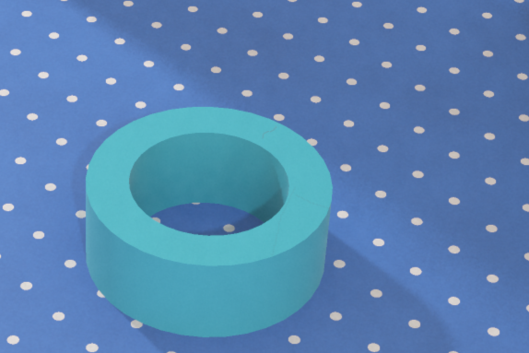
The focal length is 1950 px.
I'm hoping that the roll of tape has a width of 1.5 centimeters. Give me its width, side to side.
4.8 centimeters
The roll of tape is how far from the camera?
37 centimeters
